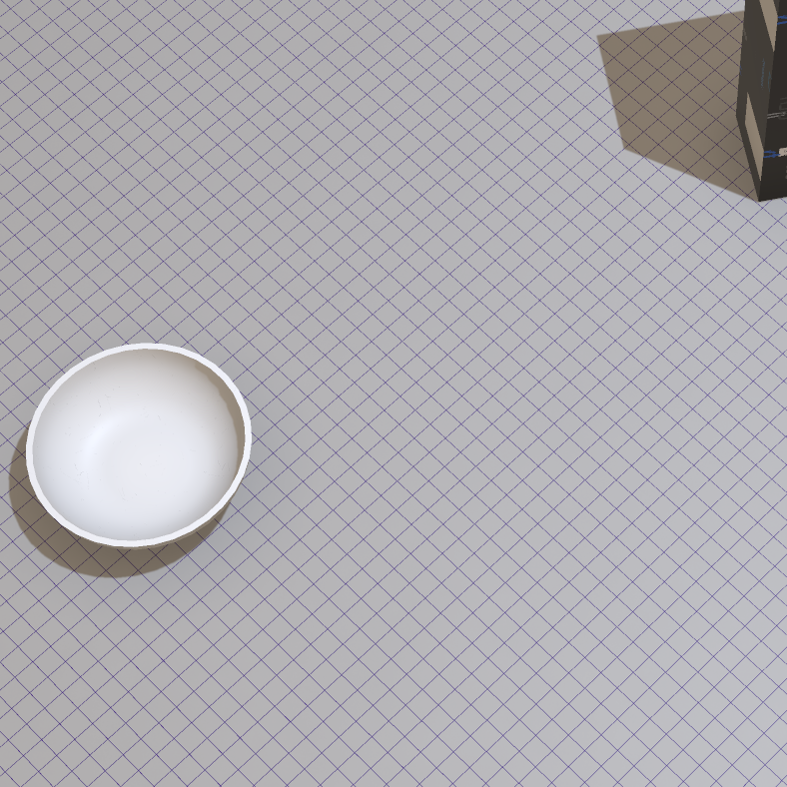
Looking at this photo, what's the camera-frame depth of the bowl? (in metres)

1.196 meters

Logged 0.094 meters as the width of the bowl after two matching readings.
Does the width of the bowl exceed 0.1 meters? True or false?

false

